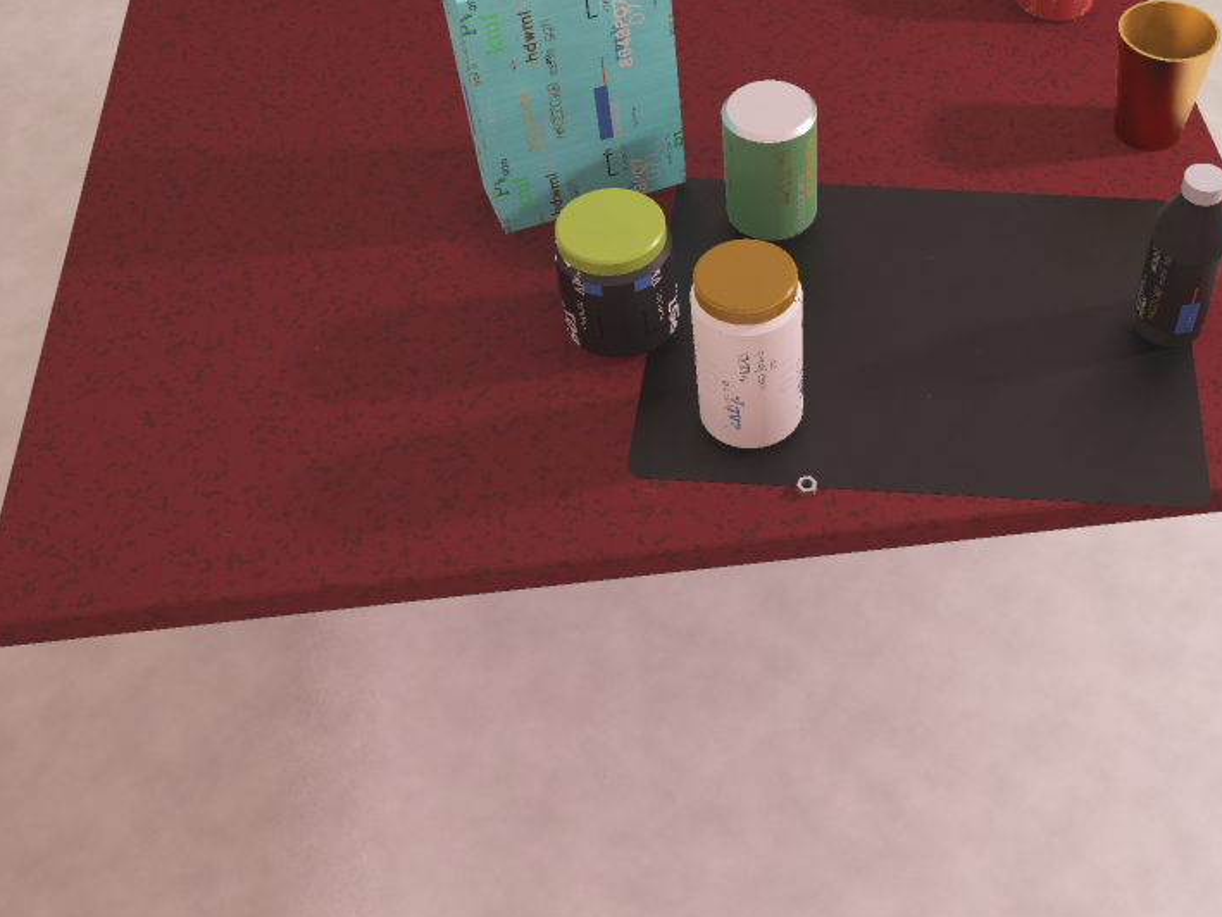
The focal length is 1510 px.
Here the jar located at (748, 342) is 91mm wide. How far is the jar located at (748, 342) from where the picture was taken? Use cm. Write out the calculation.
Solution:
Actual span ≈ 9.1 cm (from the question)
Opposite edges: (695, 343), (802, 343)
Span in pixels = 802 - 695 = 107 px
Depth = focal length * actual span / span in pixels = 1510 * 9.1 / 107 = 128.4 cm
